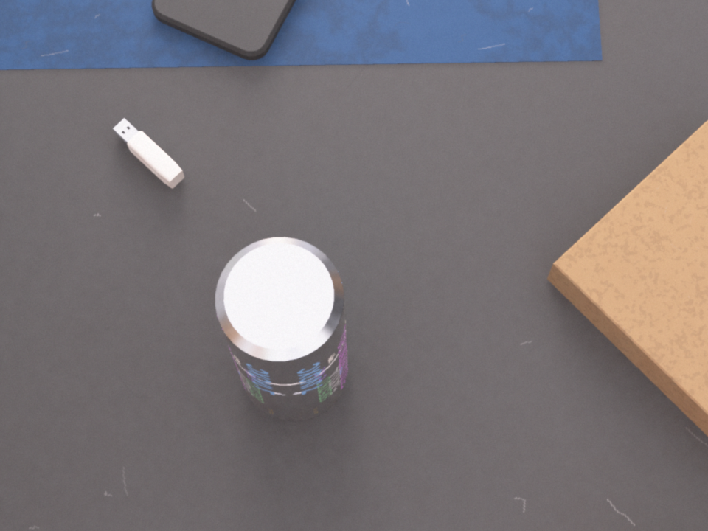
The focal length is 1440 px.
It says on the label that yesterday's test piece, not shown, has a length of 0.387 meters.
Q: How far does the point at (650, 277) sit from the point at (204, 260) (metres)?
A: Approx. 0.223 meters.
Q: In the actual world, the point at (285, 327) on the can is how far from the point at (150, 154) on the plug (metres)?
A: Approx. 0.191 meters.
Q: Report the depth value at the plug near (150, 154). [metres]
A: Approx. 0.737 meters.
